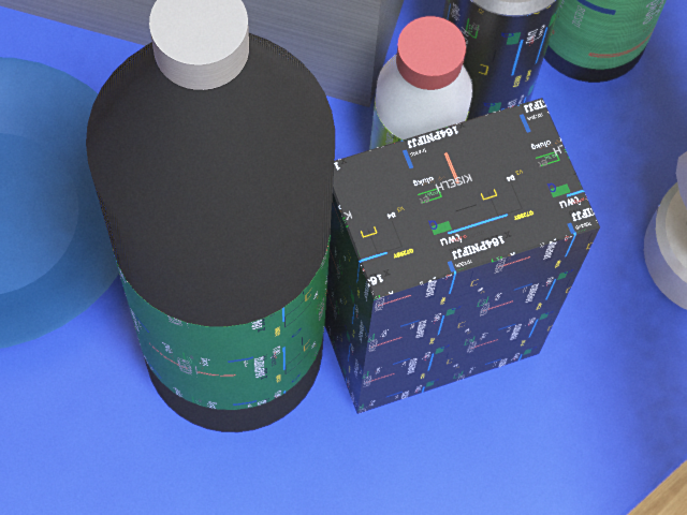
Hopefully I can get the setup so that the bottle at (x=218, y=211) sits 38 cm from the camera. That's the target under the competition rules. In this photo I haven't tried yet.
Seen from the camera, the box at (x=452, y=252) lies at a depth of 60 cm.
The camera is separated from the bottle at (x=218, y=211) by 51 cm.
